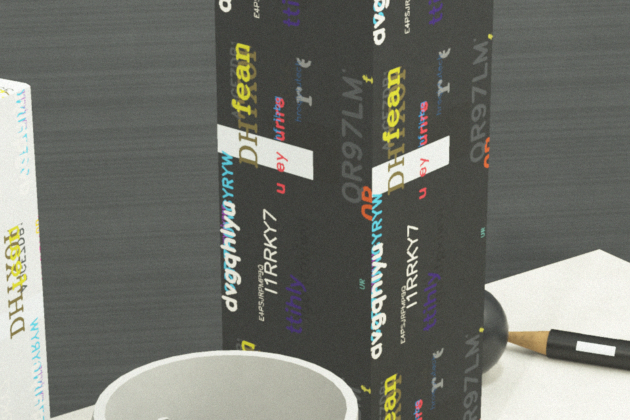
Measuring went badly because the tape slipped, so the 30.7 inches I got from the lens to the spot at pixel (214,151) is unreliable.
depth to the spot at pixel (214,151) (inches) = 41.9
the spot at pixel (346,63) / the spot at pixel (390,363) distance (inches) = 4.4
